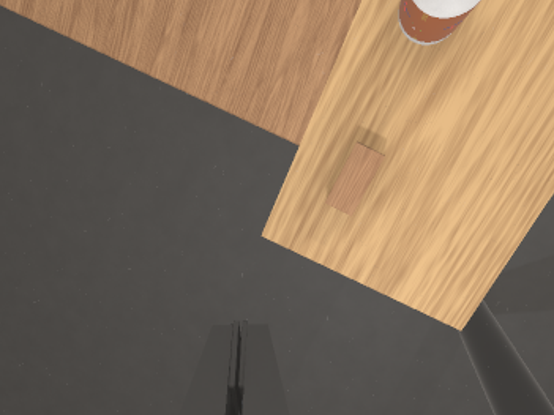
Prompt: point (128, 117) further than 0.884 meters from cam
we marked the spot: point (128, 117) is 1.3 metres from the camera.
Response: Yes

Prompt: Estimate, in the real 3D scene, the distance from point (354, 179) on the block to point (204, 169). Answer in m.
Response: 0.835

